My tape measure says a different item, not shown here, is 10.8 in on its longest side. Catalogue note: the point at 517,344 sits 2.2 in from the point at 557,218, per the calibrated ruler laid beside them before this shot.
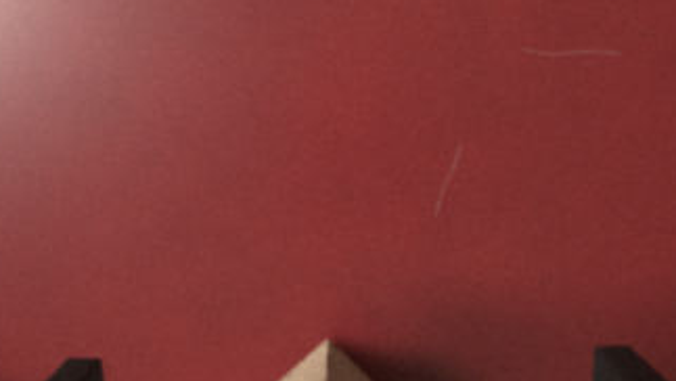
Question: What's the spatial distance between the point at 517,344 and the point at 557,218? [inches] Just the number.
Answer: 2.2

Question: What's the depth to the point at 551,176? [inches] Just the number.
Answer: 10.4

